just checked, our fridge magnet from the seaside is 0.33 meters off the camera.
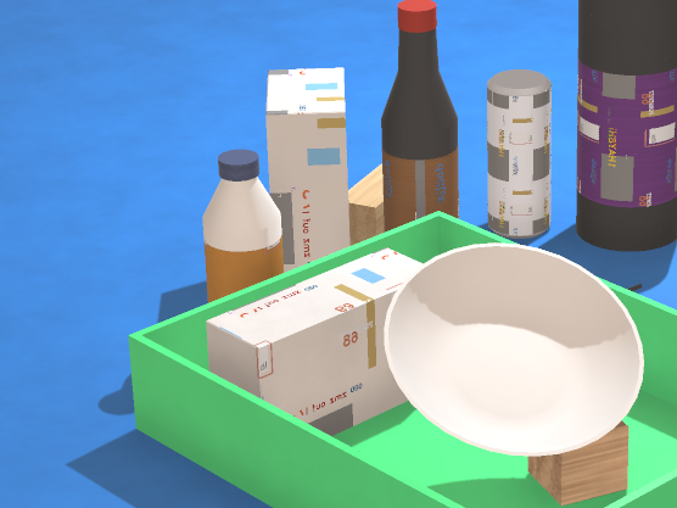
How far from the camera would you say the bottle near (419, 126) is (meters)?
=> Estimated at 1.79 m.
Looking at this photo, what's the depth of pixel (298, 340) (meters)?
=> It's about 1.59 m away.
